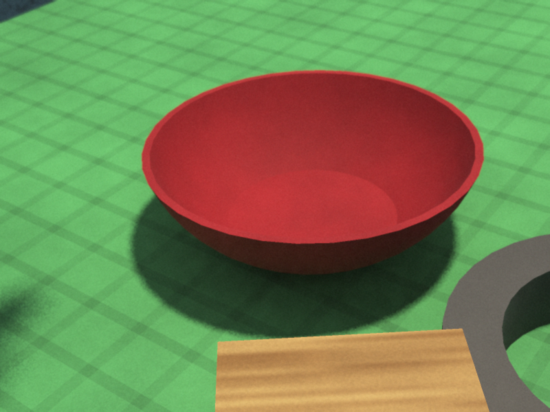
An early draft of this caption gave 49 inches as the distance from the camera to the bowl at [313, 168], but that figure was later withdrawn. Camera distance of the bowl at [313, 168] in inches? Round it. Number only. 14
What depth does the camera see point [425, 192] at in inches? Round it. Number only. 12
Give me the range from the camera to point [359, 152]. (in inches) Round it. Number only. 13
